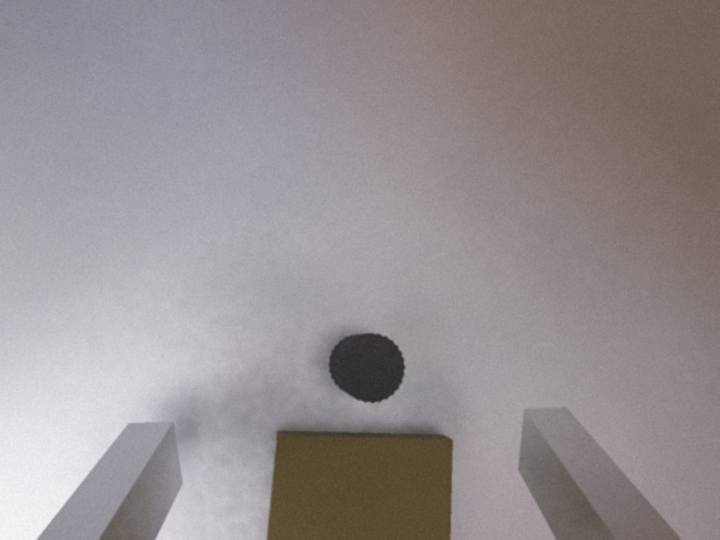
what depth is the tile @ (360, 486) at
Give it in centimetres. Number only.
13.9

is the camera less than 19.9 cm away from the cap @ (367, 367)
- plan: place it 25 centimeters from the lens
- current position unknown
Yes

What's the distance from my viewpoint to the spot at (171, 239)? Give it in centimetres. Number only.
14.7

